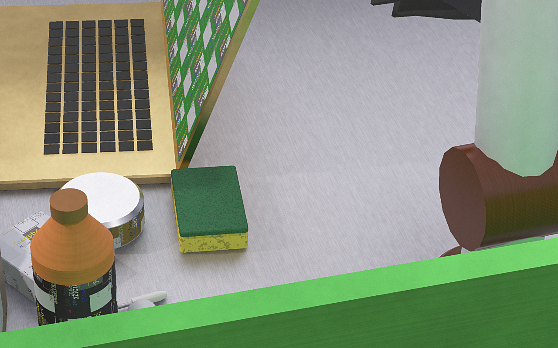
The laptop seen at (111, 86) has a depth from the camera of 138 centimetres.
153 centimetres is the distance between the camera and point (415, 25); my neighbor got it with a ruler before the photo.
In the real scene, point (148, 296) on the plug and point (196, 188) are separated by 14 centimetres, point to point.
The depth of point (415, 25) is 153 centimetres.
